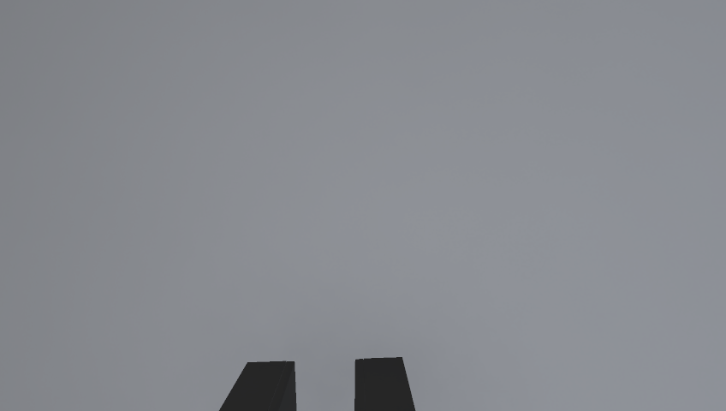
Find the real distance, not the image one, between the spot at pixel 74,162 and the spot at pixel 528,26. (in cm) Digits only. 15.4
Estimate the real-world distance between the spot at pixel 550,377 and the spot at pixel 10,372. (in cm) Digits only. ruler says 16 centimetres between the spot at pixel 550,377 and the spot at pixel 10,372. 16
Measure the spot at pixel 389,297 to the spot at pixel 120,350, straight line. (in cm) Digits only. 8.3
